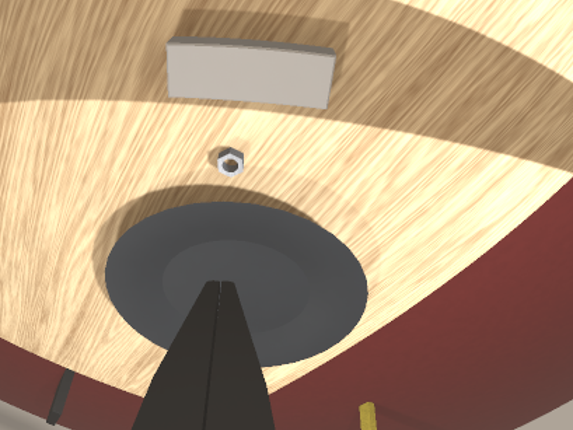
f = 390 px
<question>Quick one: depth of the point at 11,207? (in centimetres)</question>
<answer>27.4 cm.</answer>
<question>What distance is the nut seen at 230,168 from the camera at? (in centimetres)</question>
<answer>25.3 cm.</answer>
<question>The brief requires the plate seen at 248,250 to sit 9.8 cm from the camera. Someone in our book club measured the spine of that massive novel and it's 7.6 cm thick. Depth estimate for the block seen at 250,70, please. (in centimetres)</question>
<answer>19.8 cm.</answer>
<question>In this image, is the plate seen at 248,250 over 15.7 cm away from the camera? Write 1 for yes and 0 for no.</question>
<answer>1</answer>
